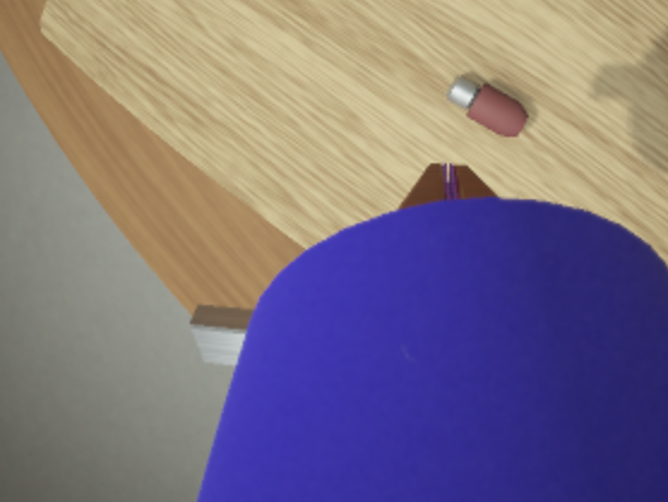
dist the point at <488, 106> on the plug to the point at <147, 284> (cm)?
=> 143.1 cm
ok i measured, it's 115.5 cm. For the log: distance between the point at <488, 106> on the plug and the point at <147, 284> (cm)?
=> 115.5 cm
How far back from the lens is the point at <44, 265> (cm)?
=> 133.6 cm
